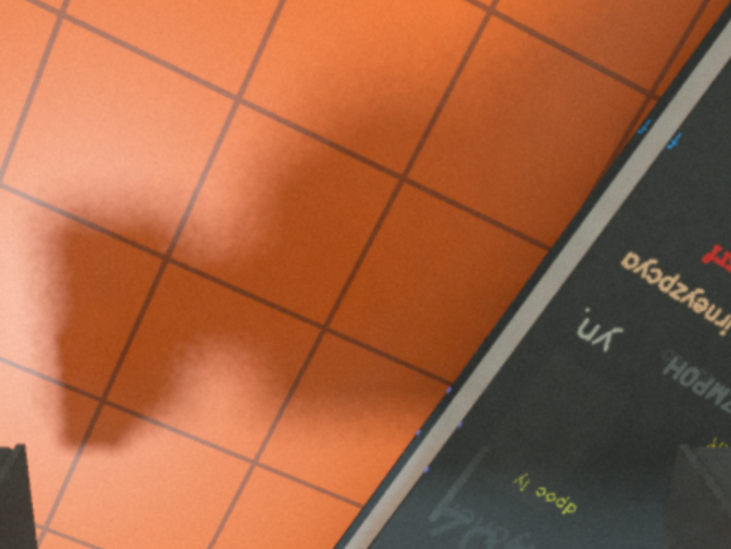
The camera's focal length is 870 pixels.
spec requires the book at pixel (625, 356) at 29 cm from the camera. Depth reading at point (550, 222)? About 14.3 cm
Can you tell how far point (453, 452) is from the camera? About 14.1 cm
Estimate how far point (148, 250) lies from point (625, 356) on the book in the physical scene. About 7.8 cm
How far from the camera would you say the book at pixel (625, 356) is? About 13.7 cm
